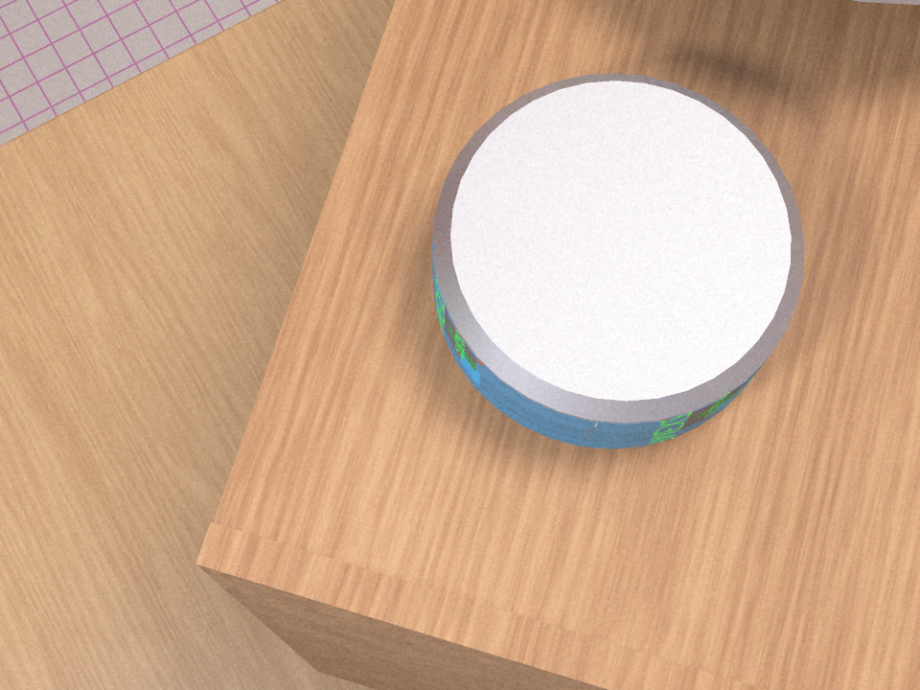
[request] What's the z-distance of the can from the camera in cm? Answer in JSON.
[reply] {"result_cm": 32.9}
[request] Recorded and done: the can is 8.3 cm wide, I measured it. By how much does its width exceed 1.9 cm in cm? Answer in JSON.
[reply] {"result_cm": 6.4}
